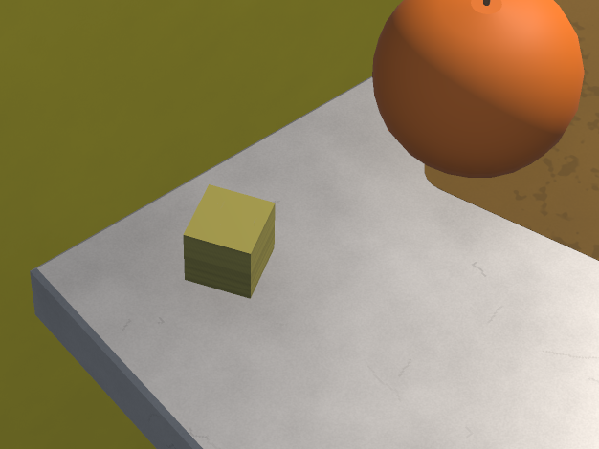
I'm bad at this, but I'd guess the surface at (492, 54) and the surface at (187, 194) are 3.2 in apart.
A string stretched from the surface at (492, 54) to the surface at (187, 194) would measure 5.1 in.
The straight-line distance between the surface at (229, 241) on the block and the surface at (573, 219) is 5.3 in.
